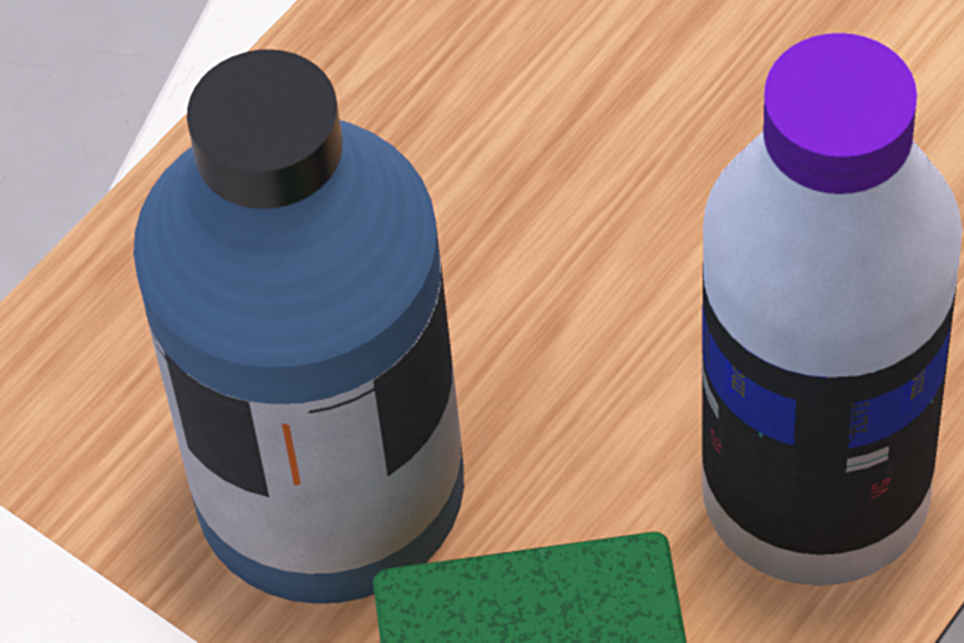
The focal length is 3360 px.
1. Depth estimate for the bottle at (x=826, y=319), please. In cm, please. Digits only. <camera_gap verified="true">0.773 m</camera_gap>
77.3
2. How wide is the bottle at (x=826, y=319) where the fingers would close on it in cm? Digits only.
5.9
